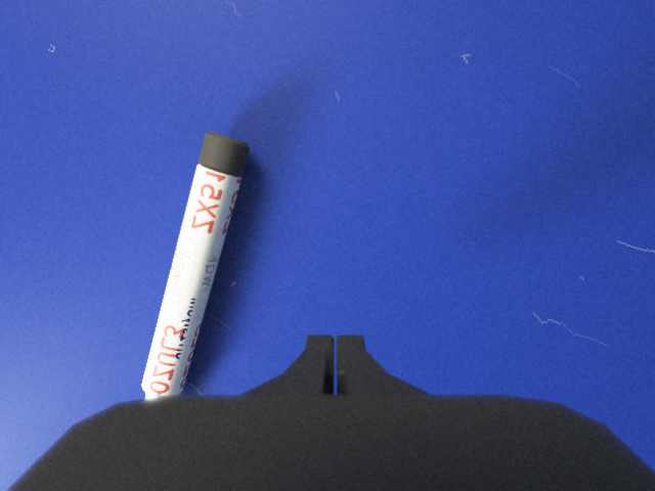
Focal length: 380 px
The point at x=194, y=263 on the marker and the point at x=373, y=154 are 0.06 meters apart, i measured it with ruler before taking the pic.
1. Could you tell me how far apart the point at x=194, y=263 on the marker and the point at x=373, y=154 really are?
0.06 meters
